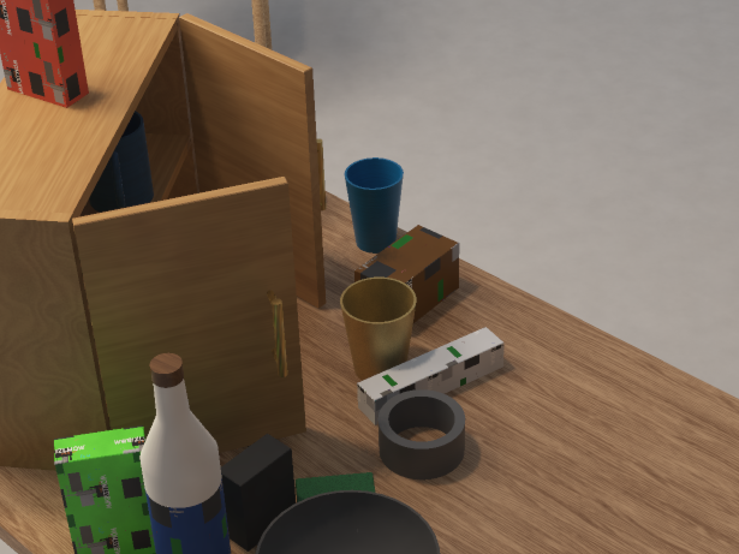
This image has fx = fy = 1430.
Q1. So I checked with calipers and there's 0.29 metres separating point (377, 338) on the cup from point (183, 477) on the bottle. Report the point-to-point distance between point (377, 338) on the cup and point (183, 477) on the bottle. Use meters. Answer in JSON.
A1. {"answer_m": 0.29}

